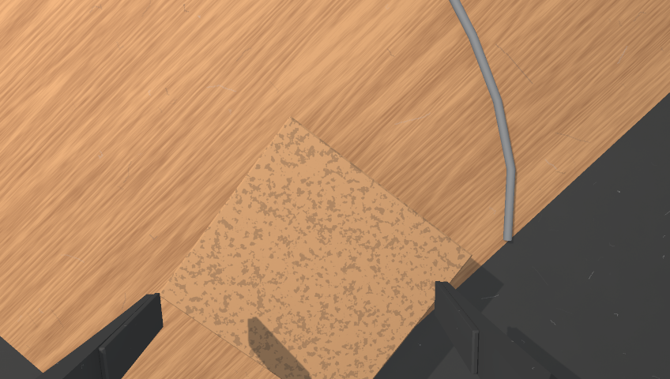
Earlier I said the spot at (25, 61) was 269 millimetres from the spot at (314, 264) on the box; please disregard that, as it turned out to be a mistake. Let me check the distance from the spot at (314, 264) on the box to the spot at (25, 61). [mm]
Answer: 206
